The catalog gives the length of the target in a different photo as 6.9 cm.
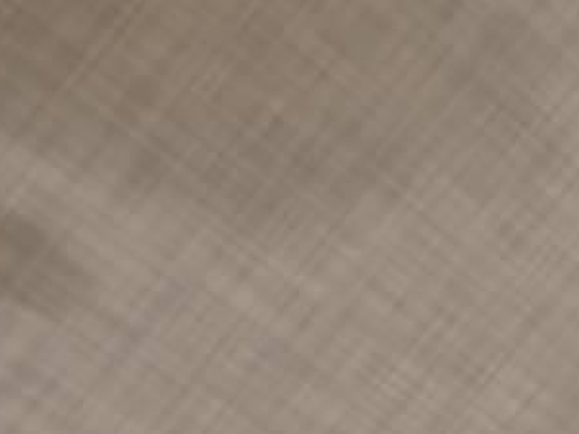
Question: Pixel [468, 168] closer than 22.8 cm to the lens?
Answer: yes

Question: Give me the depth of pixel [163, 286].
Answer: around 16.6 cm

